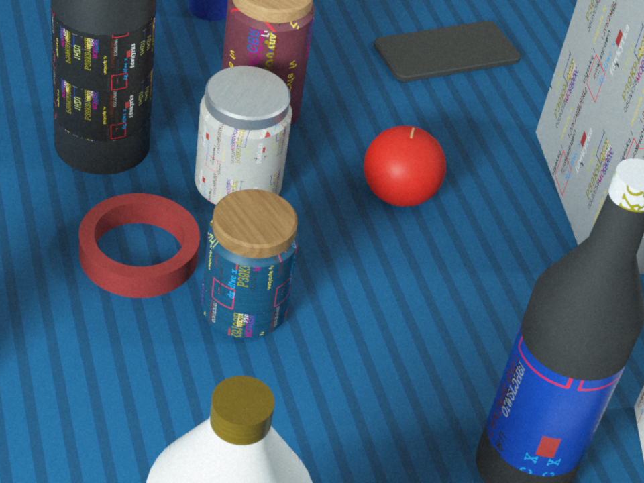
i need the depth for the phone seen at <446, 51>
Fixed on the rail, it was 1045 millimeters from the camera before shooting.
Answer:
1045 millimeters
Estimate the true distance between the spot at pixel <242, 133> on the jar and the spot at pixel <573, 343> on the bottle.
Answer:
287 millimeters
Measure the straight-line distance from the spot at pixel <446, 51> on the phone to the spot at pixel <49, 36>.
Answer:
315 millimeters
